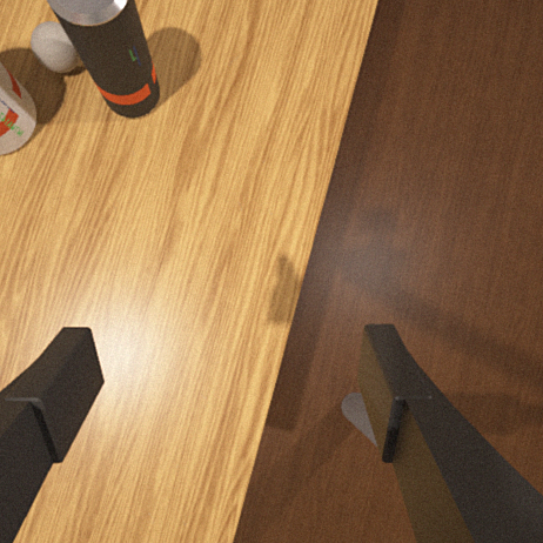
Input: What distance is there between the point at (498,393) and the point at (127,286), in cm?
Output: 135.5 cm
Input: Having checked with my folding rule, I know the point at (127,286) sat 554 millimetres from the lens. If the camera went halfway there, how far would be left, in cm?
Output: 27.7 cm
